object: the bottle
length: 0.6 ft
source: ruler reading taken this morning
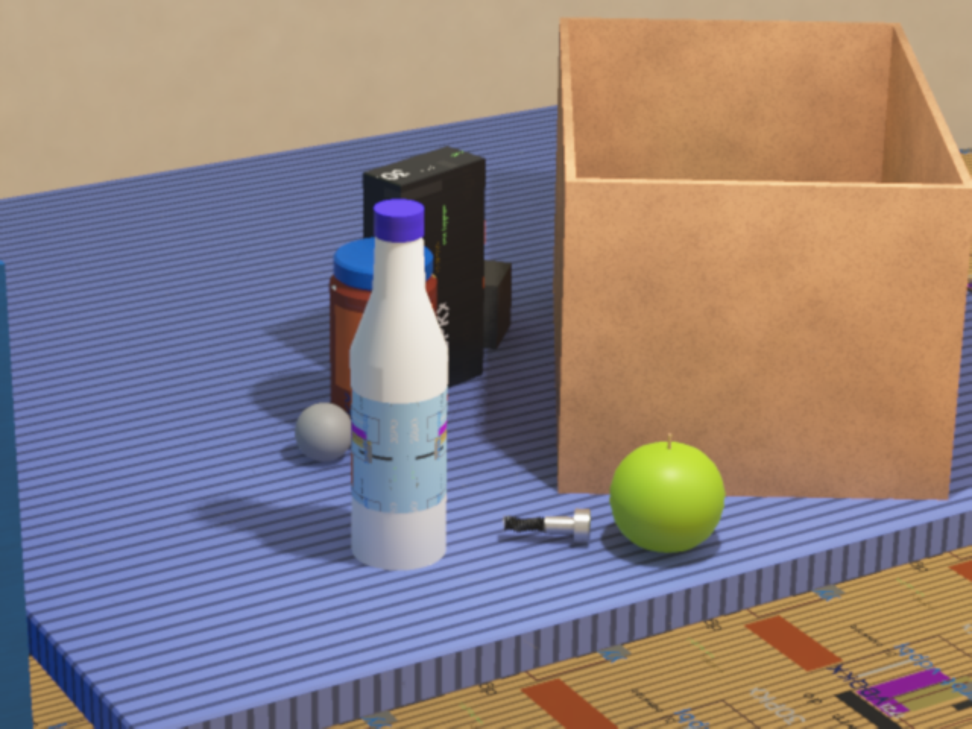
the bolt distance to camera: 4.4 ft.
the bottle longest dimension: 0.6 ft.
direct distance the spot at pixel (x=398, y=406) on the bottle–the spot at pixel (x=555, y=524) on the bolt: 0.4 ft.
